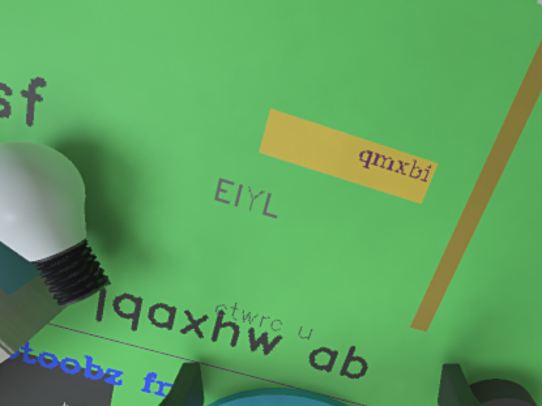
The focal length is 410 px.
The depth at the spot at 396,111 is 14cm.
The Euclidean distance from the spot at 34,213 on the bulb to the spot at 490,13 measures 15.7cm.
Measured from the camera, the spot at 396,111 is 14cm away.
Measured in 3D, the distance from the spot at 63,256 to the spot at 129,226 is 2.6cm.
